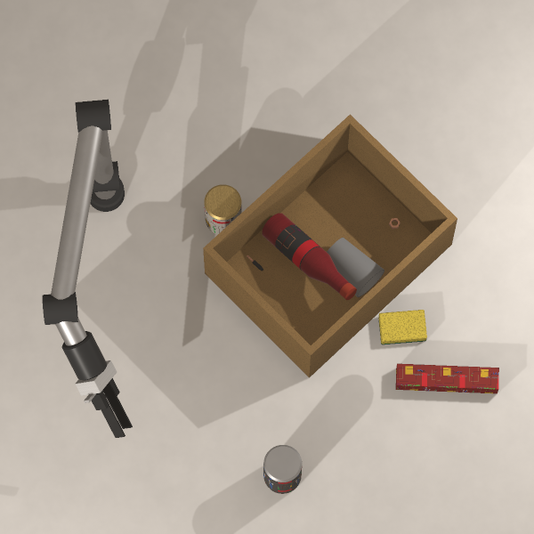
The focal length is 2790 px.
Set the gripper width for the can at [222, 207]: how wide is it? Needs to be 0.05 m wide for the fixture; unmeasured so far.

0.08 m, roughly.

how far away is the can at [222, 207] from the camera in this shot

The camera is 5.51 m from the can at [222, 207].

